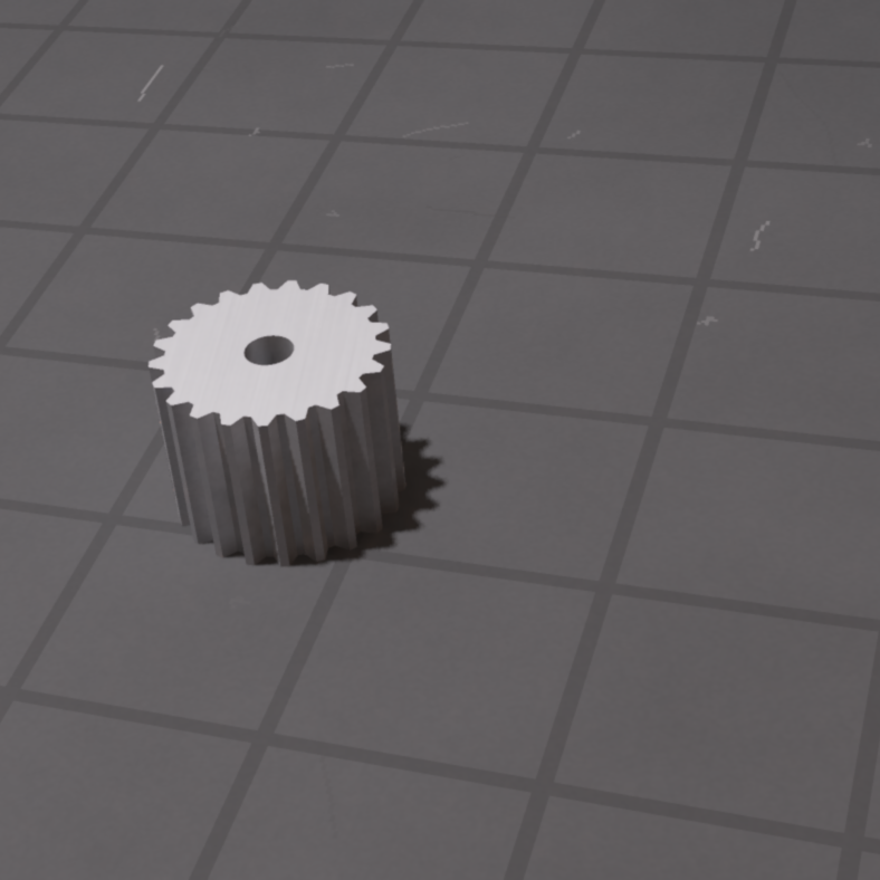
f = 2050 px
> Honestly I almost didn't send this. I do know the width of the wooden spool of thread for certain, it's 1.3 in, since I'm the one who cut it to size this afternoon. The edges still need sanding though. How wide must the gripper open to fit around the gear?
approx. 1.1 in
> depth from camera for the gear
approx. 9.1 in
